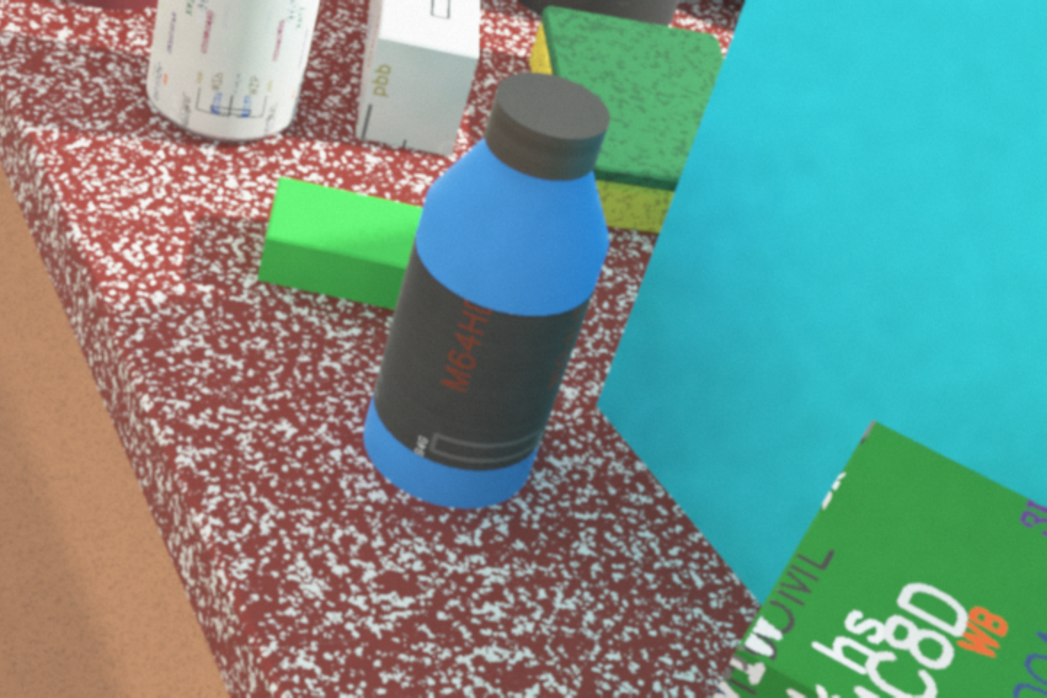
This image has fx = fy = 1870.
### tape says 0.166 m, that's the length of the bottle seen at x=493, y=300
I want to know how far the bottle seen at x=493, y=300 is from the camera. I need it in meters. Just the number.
0.636

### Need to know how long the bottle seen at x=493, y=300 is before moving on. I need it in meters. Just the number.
0.166

